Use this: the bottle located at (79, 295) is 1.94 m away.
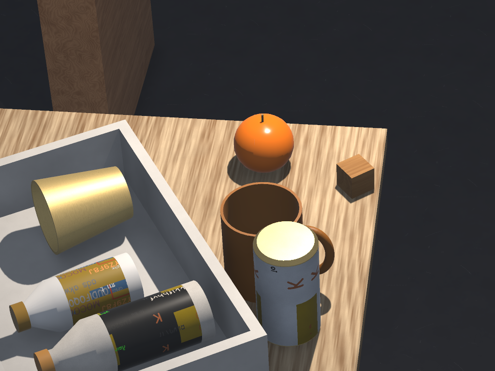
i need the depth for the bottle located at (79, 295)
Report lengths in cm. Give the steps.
Distance from the camera = 194.0 cm (as stated)
Answer: 194.0 cm
